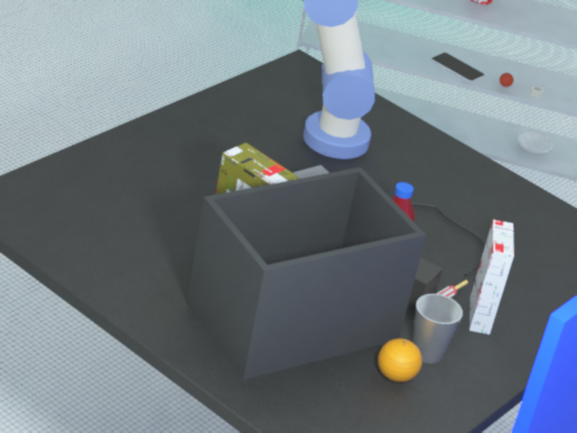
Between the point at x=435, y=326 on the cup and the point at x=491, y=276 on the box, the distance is 0.15 m.
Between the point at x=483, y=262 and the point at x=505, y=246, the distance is 0.08 m.
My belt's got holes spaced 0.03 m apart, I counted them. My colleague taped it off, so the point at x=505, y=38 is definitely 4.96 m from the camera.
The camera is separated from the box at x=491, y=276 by 2.54 m.
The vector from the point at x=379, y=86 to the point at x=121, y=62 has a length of 0.77 m.
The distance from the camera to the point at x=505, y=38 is 4.96 m.
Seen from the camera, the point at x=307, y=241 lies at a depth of 2.59 m.
